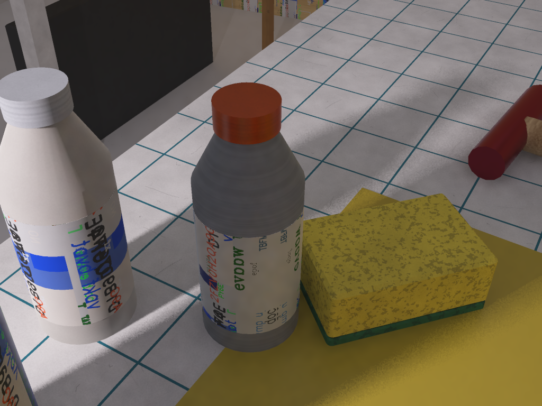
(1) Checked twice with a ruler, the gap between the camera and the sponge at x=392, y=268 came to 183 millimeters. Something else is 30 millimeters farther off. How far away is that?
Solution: 213 millimeters
